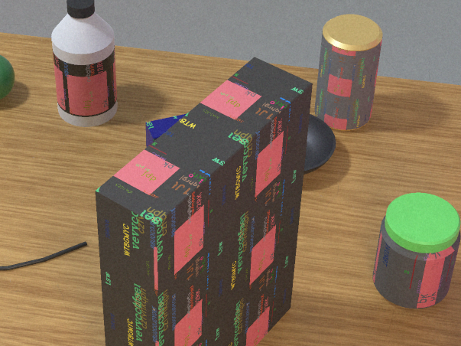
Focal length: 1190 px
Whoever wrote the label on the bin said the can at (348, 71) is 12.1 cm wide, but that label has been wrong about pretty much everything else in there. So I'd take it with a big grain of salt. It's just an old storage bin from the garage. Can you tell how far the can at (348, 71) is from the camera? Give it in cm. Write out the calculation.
Actual span ~ 6.4 cm
Endpoints: (319, 68), (376, 76)
Apparent span = sqrt((376 - 319)**2 + (76 - 68)**2) = 58 px
Distance from the camera = focal length * actual span / apparent span = 1190 * 6.4 / 58 = 131.3 cm
